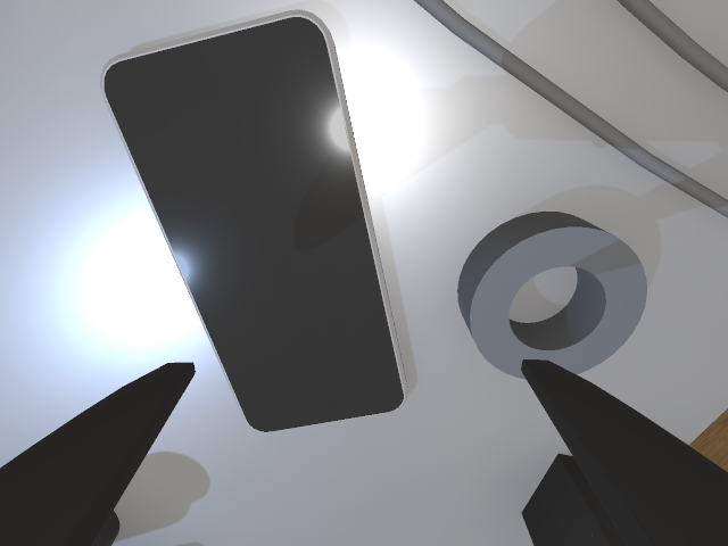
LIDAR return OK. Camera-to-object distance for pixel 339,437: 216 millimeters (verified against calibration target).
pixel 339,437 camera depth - 216 millimeters
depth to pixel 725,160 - 158 millimeters
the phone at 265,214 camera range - 156 millimeters
